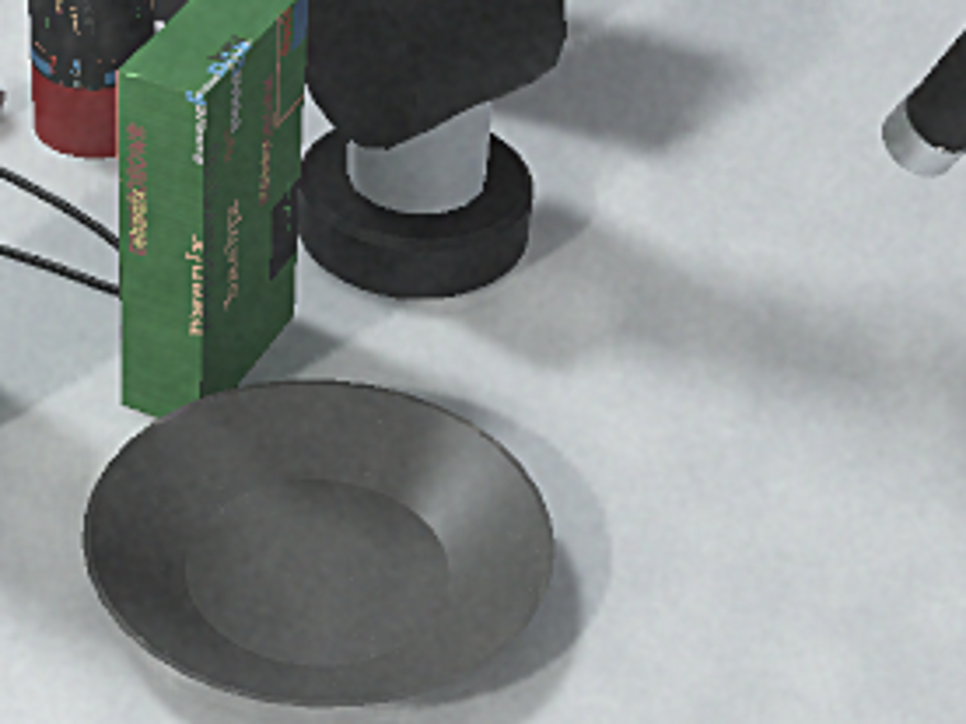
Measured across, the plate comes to 18.4 centimeters.
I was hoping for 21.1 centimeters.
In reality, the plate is 18.4 centimeters wide.
